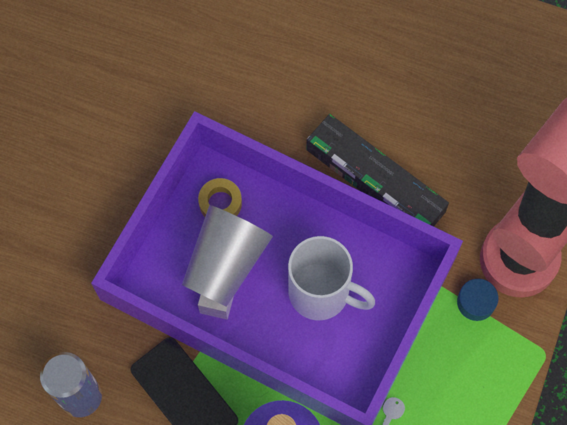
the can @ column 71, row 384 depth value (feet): 4.6
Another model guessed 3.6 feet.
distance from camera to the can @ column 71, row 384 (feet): 4.6
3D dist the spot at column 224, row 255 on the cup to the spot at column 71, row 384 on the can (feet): 0.8
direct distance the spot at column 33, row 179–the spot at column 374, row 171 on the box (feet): 1.5
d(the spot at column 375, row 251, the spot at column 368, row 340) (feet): 0.4
